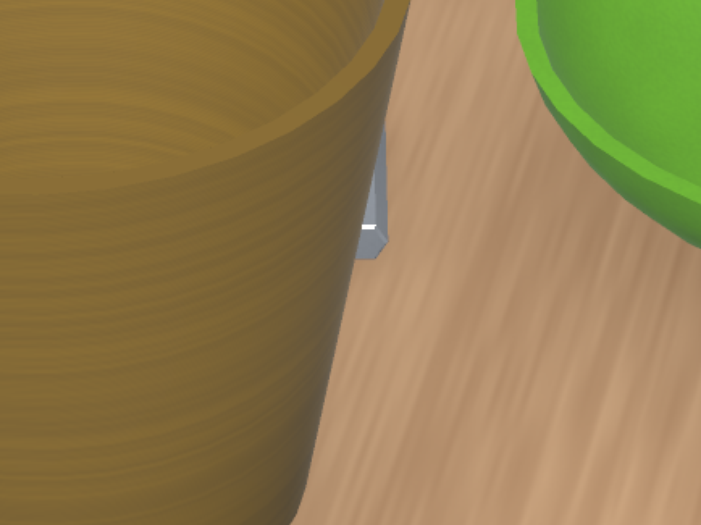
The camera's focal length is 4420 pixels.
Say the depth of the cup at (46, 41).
58.7 centimetres

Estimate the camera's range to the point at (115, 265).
51.2 centimetres

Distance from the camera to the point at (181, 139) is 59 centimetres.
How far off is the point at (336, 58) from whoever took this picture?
56.1 centimetres

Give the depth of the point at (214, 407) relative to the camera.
53.8 centimetres

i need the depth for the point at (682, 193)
58.6 centimetres

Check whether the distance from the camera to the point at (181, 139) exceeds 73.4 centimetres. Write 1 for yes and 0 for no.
0

